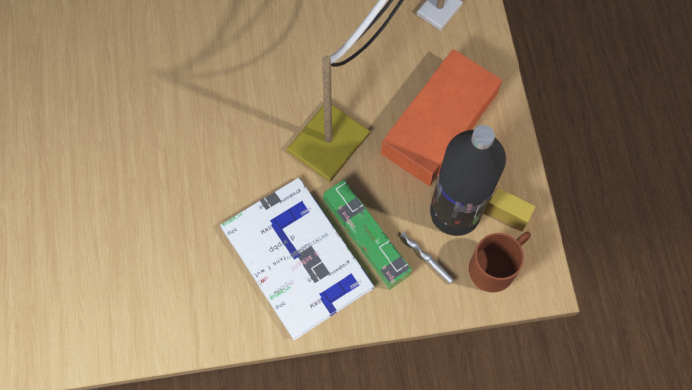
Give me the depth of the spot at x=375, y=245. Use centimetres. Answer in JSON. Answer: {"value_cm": 145}
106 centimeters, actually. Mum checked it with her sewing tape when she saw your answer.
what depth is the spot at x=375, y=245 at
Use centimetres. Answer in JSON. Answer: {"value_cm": 106}
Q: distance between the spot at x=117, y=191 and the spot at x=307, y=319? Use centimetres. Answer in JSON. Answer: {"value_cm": 29}
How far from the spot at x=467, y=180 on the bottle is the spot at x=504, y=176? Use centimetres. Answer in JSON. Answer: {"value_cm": 20}
